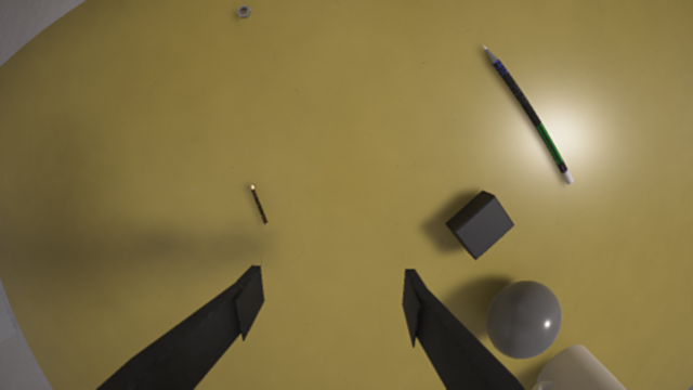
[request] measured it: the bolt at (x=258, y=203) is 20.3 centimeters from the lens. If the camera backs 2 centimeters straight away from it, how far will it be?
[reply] 22.3 centimeters
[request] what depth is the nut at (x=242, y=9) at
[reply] 18.1 centimeters
